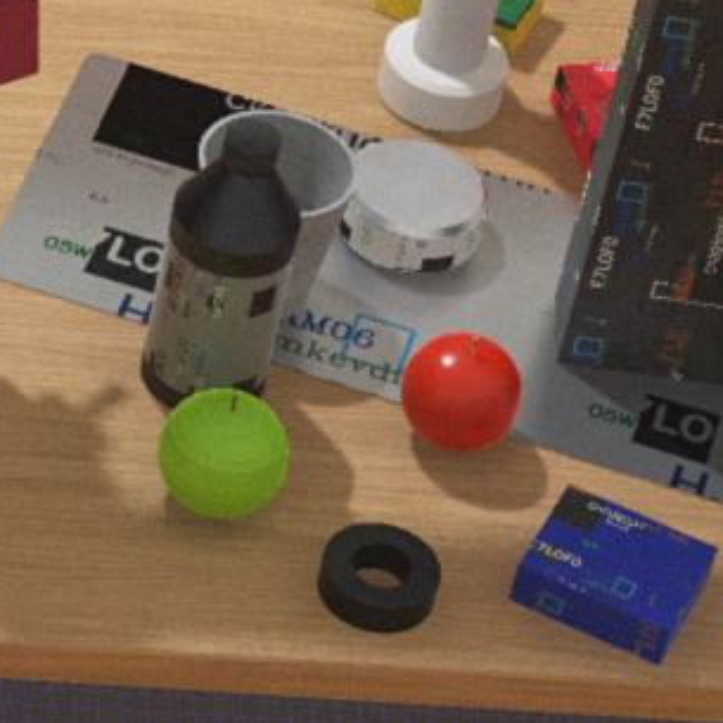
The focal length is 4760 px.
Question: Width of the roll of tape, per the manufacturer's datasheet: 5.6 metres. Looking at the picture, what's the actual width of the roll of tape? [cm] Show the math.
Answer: 5.6 metres can't be right, so I'll go by the picture.
Distance from the camera ~ 249.7 cm
Edge pixels: (321, 563), (436, 592)
Size in pixels = sqrt((436 - 321)**2 + (592 - 563)**2) = 119 px
Real size = distance from the camera * size in pixels / focal length = 249.7 * 119 / 4760 = 6.2 cm
